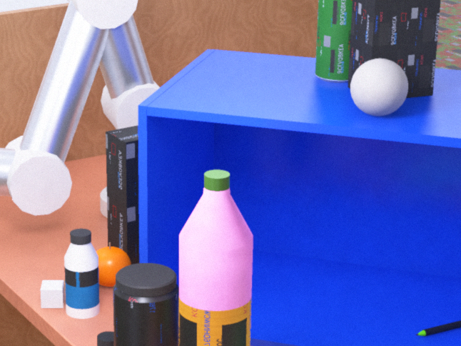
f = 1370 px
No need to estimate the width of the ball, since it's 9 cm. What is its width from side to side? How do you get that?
Actual size ≈ 9.0 cm (from the question)
Answer: 9.0 cm
